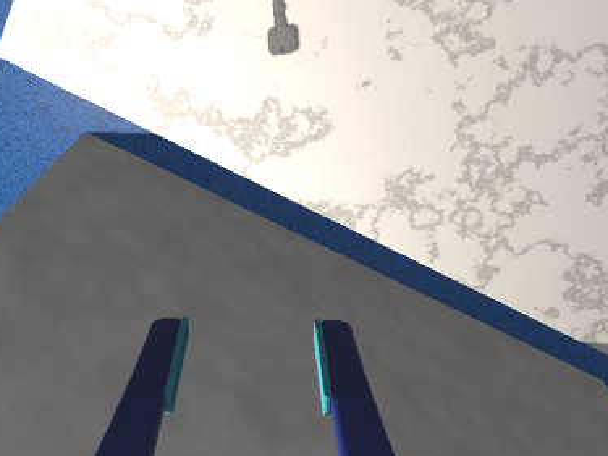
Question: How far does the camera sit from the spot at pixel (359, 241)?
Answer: Roughly 120.6cm.

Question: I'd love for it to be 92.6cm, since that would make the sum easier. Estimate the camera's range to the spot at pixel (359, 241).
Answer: Roughly 120.6cm.

